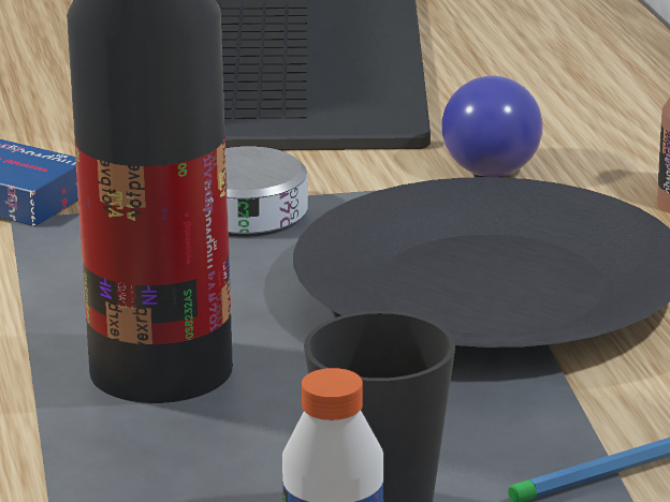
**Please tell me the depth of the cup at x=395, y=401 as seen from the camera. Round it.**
1.28 metres

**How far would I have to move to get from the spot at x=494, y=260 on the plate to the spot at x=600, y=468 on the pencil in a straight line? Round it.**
0.29 metres

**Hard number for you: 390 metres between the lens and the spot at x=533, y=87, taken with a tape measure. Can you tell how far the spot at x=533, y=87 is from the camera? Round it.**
About 1.94 metres, going by the photo. Is 390 metres a typo?

